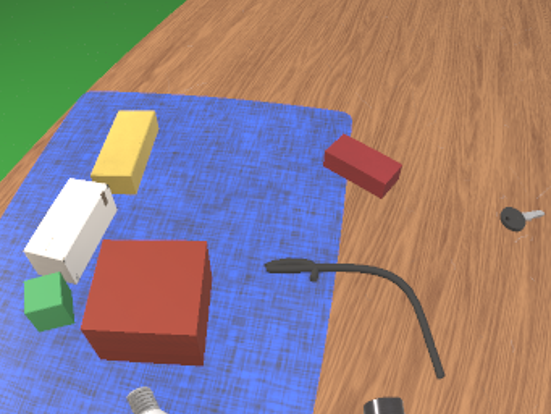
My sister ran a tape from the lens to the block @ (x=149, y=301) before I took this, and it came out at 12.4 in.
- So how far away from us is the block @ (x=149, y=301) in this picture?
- 12.4 in
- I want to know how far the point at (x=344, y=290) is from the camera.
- ~15.1 in
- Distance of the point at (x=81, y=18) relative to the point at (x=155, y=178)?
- ~94.6 in
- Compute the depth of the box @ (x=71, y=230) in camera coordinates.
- ~14.7 in
